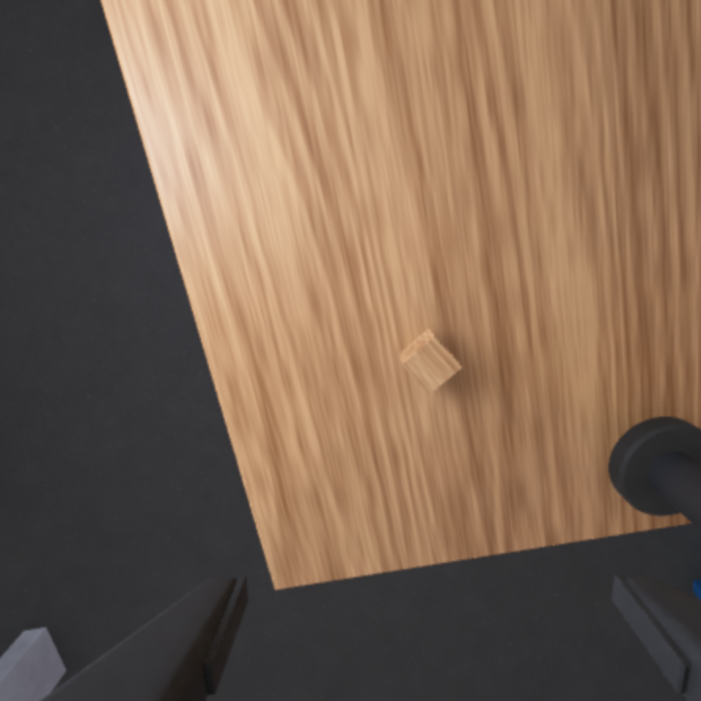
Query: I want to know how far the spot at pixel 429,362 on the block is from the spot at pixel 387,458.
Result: about 11.1 cm
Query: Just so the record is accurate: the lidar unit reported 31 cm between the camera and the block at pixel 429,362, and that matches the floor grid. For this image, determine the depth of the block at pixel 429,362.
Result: 31 cm
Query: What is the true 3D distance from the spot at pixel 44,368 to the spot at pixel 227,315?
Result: about 102.7 cm
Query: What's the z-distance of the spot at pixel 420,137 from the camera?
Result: about 30.2 cm
